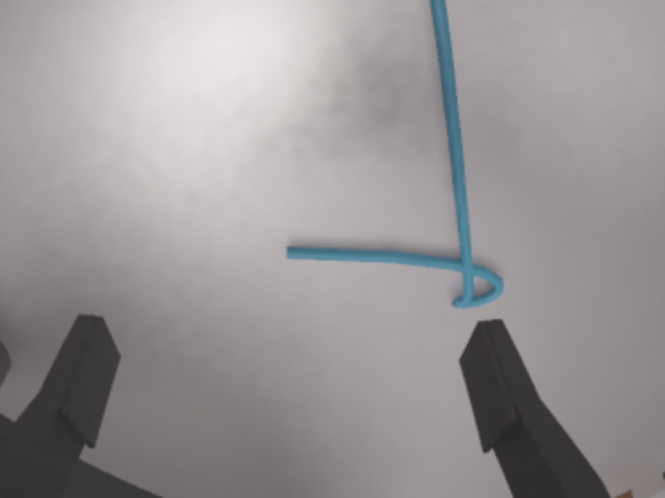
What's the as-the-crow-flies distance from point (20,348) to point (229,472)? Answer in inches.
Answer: 7.8
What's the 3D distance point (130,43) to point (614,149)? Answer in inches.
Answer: 7.5
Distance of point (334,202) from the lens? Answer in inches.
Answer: 6.5
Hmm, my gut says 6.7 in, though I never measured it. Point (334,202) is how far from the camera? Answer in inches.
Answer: 6.5
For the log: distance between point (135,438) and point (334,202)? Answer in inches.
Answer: 10.4
